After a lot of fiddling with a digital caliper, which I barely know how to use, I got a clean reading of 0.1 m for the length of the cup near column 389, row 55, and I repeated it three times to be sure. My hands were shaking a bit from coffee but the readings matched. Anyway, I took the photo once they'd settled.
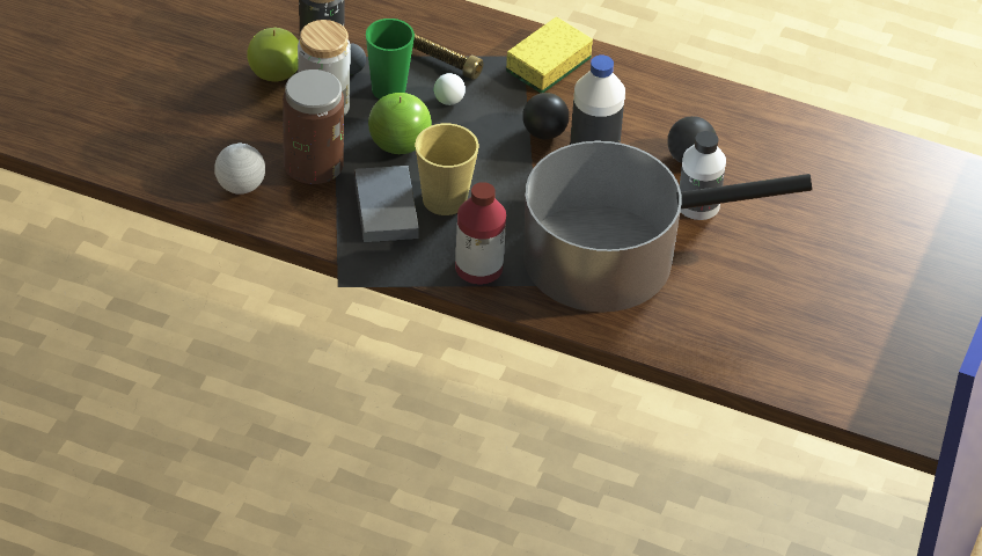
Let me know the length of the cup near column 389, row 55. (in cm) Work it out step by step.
Real span = 10.0 cm (as stated)
No estimate is needed, so the answer is 10.0 cm.
